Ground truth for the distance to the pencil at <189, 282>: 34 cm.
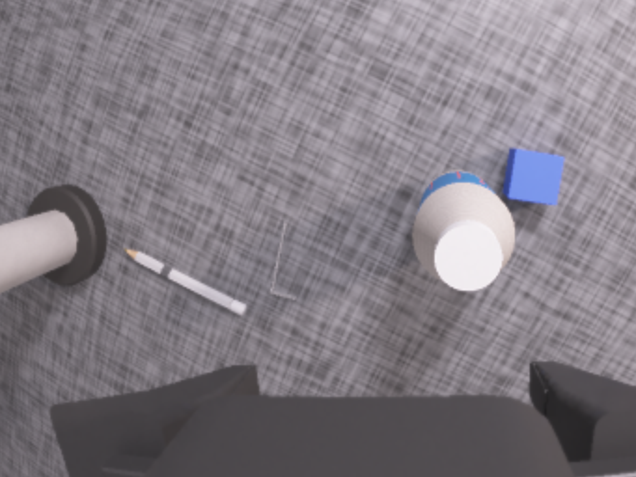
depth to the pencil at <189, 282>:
34 cm.
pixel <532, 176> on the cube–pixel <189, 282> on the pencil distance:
22 cm.
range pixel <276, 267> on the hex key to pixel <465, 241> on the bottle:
17 cm.
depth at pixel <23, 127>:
36 cm.
